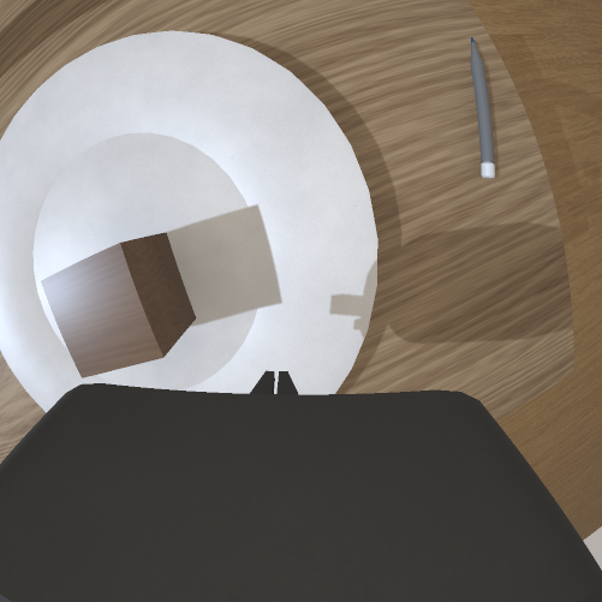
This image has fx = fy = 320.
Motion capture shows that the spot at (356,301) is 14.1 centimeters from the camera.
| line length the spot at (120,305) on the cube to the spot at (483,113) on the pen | 18.2 centimeters. |
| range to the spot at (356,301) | 14.1 centimeters. |
